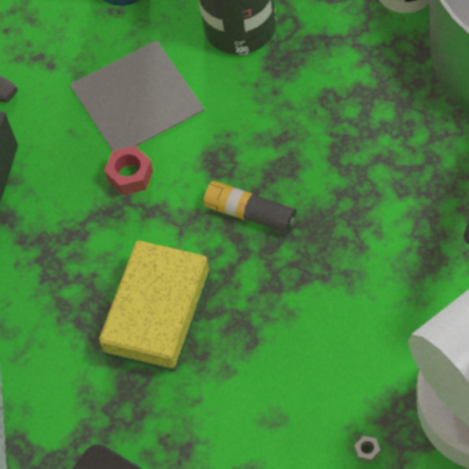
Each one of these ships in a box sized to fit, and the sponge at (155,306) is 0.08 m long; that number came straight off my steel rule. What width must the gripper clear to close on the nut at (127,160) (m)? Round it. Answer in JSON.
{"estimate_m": 0.03}
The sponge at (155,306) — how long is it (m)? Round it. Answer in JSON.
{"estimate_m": 0.08}
